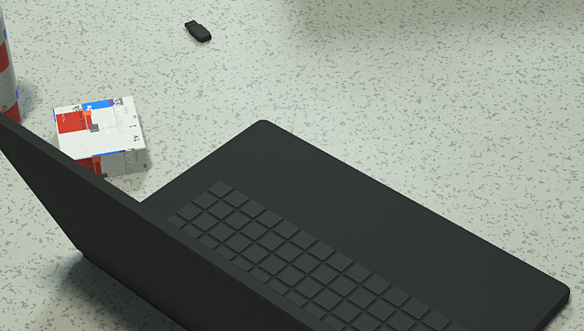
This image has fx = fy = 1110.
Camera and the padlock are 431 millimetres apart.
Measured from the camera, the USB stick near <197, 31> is 1153 millimetres away.
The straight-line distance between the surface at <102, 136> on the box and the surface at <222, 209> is 137 millimetres.
